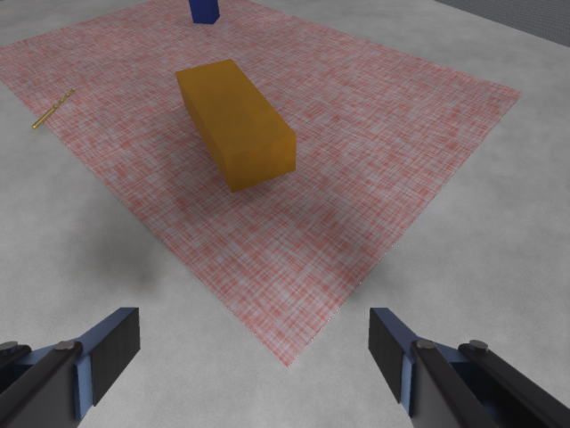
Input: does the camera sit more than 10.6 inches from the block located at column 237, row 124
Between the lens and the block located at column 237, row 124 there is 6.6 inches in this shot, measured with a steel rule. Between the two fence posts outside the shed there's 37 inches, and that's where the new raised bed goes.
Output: No.
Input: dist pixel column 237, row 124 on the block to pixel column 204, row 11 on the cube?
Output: 8.3 inches.
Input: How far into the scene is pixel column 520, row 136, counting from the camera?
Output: 7.8 inches.
